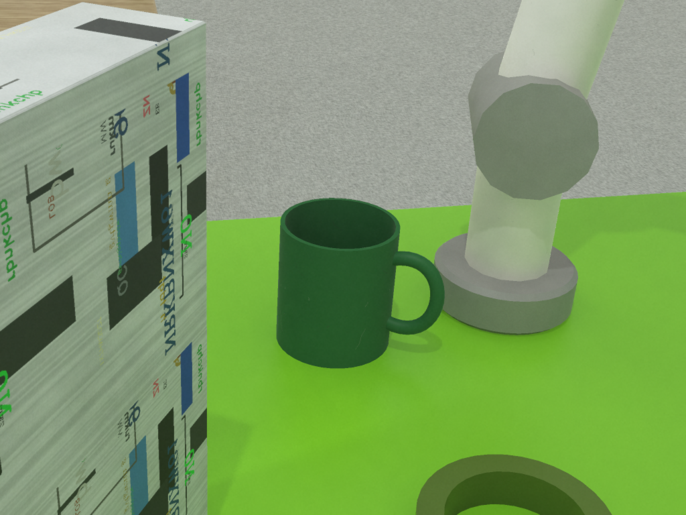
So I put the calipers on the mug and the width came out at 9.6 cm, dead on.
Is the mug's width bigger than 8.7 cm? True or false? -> True
